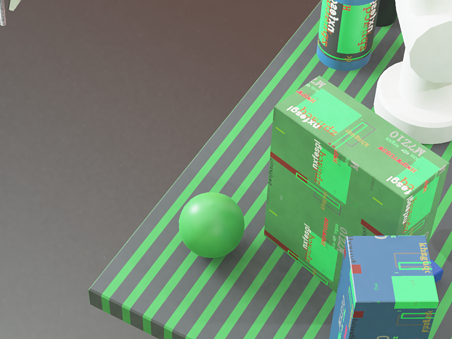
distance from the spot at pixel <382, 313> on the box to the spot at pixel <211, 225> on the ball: 24.5 centimeters
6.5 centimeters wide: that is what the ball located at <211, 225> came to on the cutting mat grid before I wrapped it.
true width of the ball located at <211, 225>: 6.5 centimeters
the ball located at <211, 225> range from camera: 106.1 centimeters
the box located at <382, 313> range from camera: 88.3 centimeters
